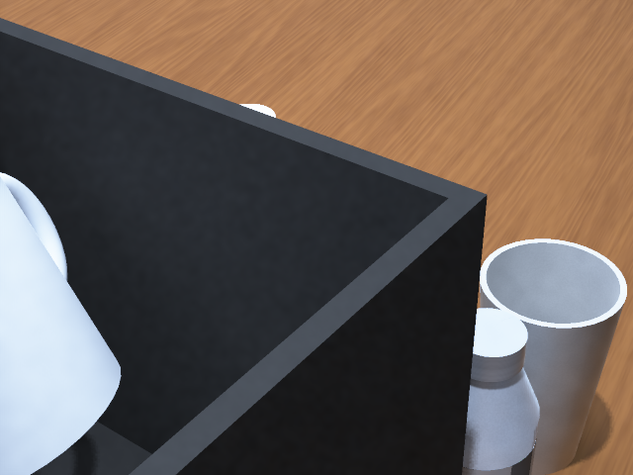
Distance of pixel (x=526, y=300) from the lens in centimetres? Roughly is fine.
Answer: 55 centimeters.
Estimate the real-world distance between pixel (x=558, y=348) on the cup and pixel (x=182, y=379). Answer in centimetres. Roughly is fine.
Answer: 17 centimeters.
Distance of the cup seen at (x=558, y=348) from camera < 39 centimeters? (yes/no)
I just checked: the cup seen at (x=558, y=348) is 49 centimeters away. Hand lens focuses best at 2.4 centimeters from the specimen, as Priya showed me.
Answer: No.
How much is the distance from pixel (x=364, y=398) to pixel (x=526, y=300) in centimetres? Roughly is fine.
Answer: 23 centimeters.
